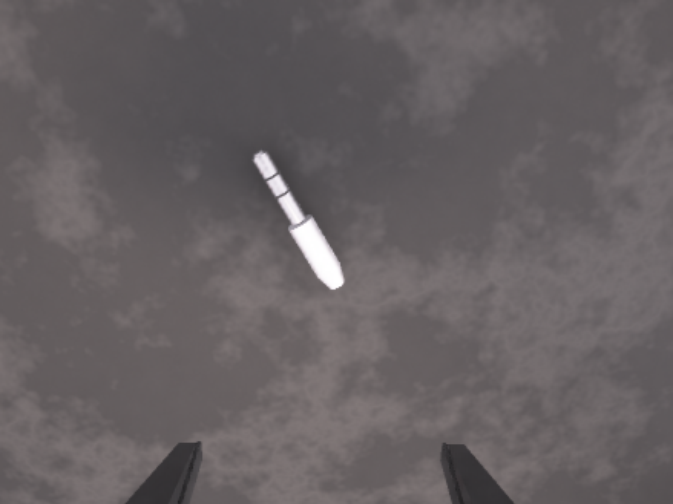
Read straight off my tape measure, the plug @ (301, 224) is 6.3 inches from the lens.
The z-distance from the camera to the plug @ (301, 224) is 6.3 inches.
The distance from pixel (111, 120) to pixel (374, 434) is 5.1 inches.
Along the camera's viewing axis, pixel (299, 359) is 7.3 inches out.
